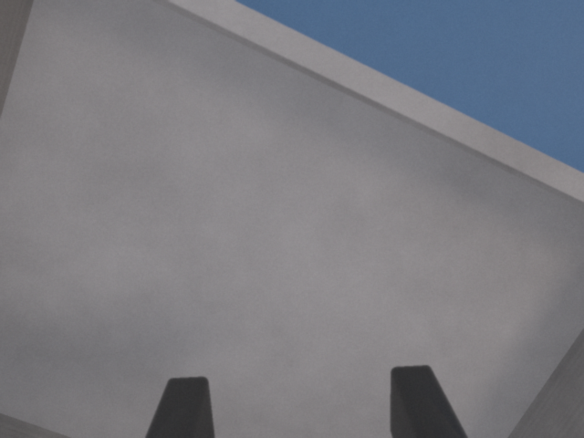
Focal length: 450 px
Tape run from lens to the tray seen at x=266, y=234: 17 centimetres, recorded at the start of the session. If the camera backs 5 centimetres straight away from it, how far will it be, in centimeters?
22 centimetres
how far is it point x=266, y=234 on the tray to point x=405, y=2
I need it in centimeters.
9.3 centimetres
